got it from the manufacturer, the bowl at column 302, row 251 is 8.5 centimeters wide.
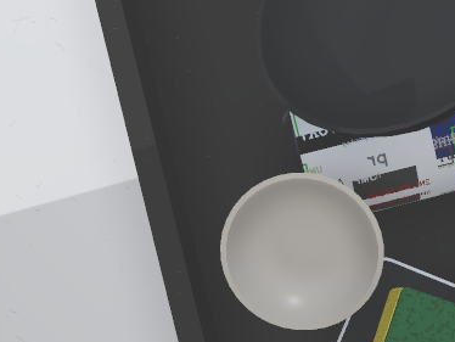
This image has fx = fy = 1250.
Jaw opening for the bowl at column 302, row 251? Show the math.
True span ~ 8.5 cm (as stated)
So the width is 8.5 cm.
